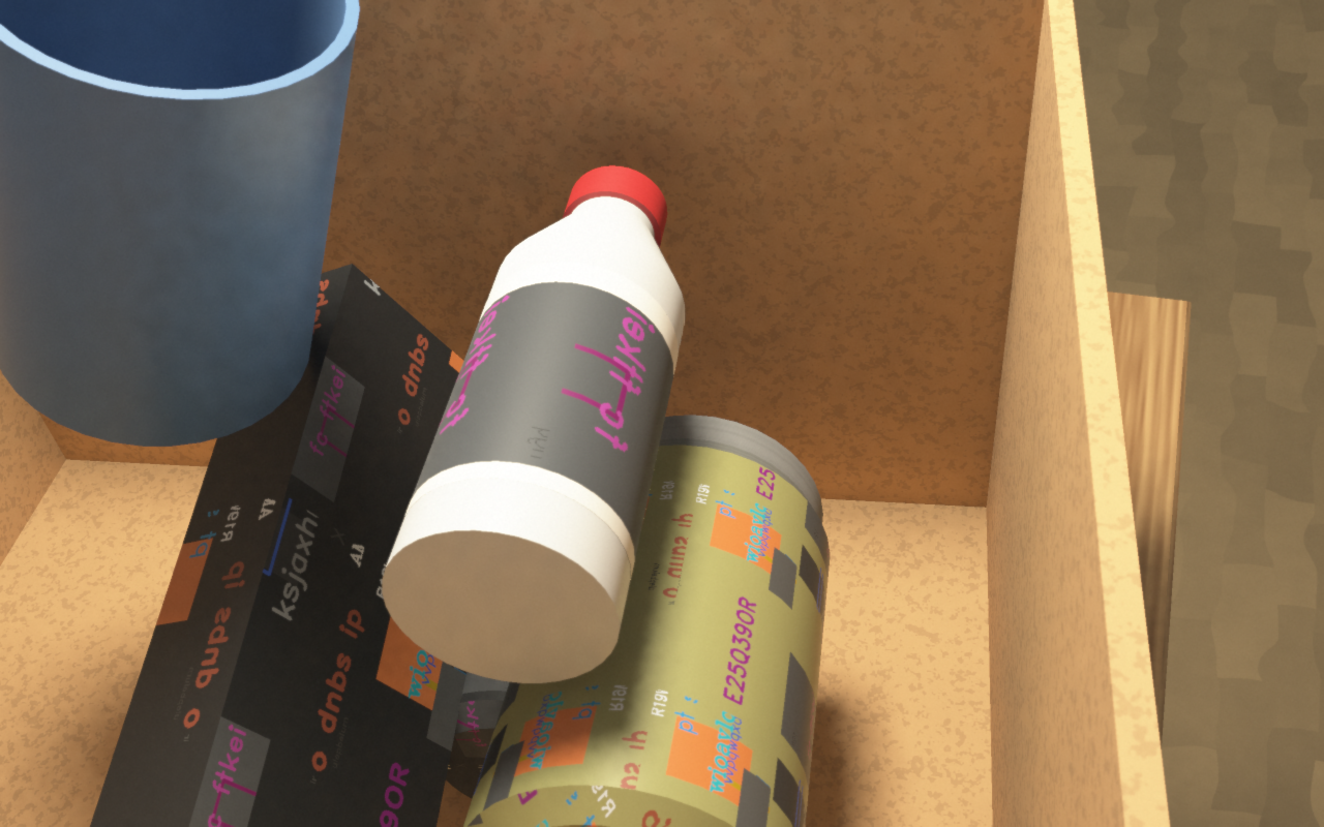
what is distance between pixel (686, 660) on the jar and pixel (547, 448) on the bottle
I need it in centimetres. 6.6
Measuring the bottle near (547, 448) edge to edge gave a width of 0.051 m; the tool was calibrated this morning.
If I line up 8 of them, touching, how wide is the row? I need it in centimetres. 40.8
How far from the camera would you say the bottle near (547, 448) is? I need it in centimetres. 30.1
